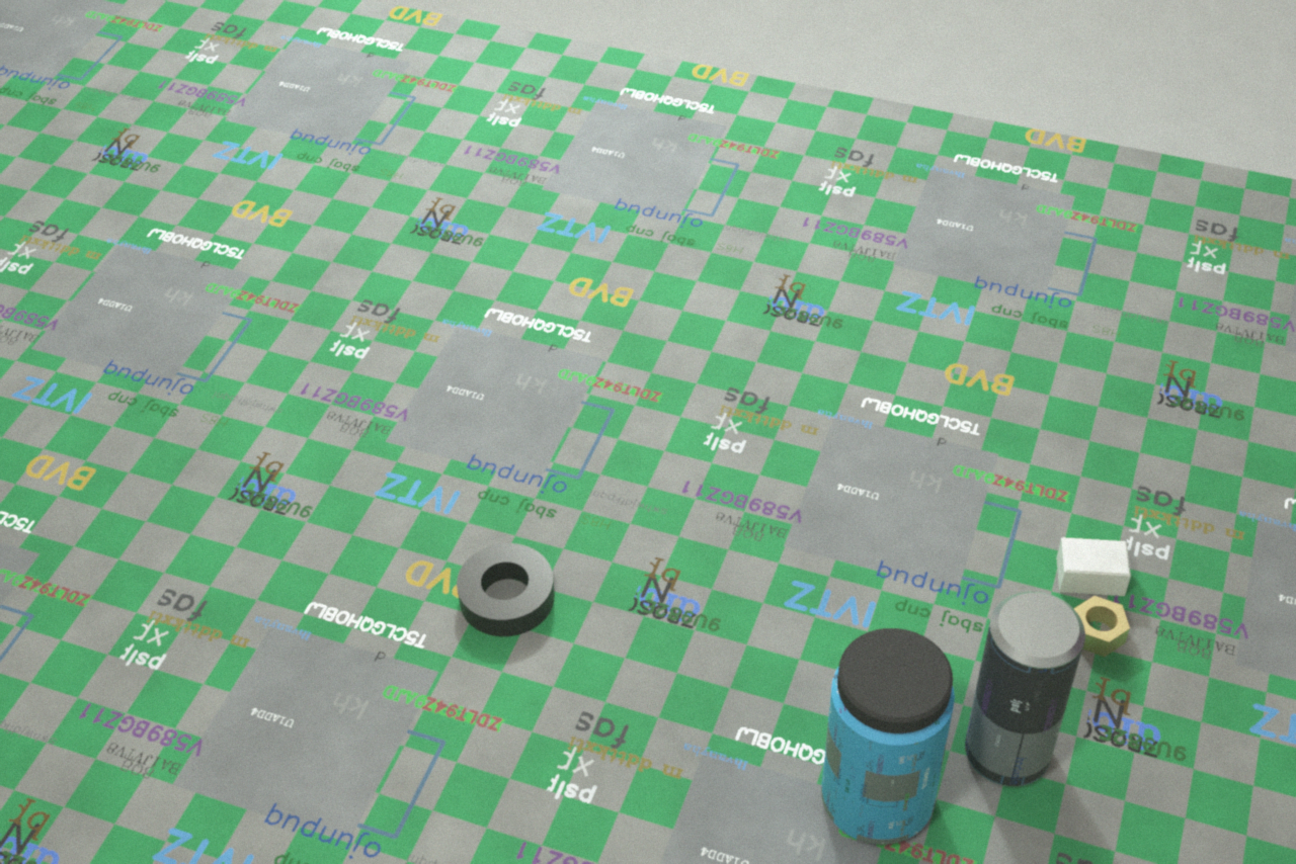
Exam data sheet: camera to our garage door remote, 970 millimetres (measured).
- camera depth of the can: 968 millimetres
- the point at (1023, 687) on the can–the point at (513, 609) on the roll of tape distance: 339 millimetres
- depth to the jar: 938 millimetres
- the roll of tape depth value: 1125 millimetres
